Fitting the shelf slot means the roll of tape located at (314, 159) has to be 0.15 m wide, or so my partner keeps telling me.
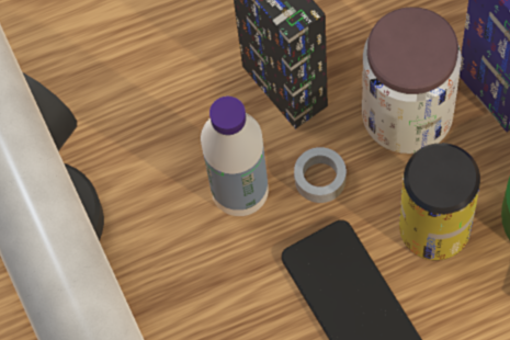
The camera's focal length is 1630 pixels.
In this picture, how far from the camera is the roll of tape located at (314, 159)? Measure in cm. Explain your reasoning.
Real size ≈ 4.6 cm
Endpoints: (294, 174), (344, 174)
Size in the image = 344 - 294 = 50 px
Distance = focal length · real size / size in the image = 1630 · 4.6 / 50 = 150.0 cm
